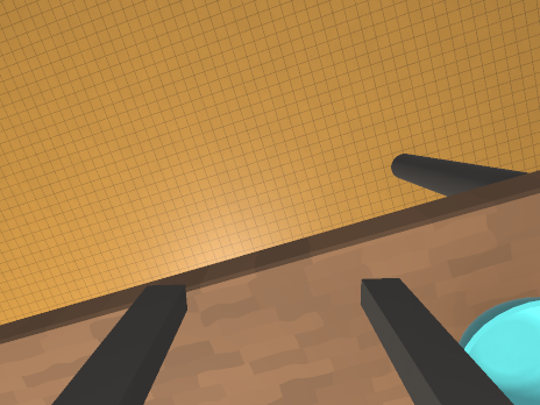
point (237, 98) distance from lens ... 105 cm
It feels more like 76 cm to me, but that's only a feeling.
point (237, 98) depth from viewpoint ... 105 cm
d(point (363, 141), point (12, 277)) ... 147 cm
